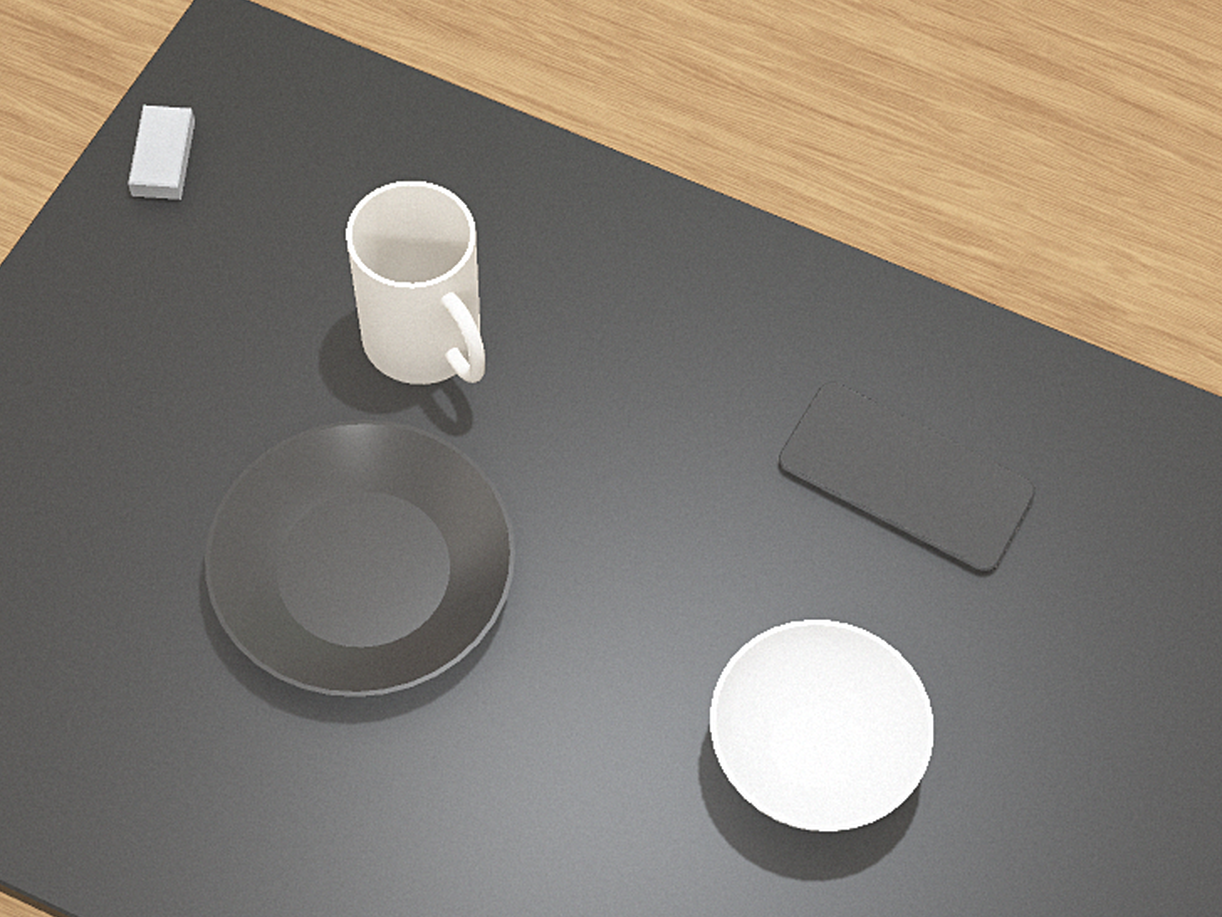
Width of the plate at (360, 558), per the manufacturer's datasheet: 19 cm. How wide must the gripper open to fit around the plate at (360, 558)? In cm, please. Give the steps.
Physical size = 19.0 cm (given)
There's nothing to calculate: the width is 19.0 cm.
